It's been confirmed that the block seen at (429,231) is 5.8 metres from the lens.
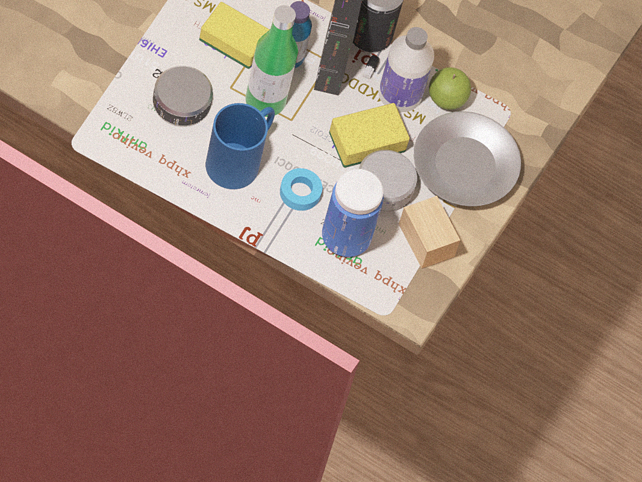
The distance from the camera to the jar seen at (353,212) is 5.69 metres.
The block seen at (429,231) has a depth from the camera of 5.8 metres.
